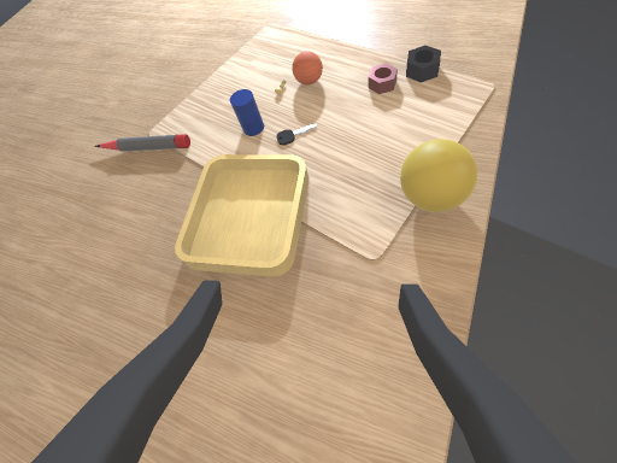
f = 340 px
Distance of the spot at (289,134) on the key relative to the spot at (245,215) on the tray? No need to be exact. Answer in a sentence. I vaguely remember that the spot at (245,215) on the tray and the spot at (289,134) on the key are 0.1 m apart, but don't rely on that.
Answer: From the spot at (245,215) on the tray to the spot at (289,134) on the key it is 0.12 m.
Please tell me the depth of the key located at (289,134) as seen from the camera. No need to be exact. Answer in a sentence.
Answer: The distance between the lens and the key located at (289,134) is 0.42 m.
